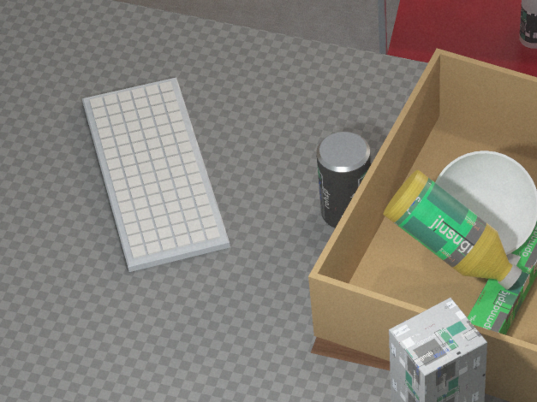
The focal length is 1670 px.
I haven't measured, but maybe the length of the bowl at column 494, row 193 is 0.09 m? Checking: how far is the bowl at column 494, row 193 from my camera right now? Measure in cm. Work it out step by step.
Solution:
True size ≈ 12.6 cm
Endpoints: (461, 156), (532, 229)
Apparent size = sqrt((532 - 461)^2 + (229 - 156)^2) = 102 px
Distance = focal length * true size / apparent size = 1670 * 12.6 / 102 = 206.3 cm
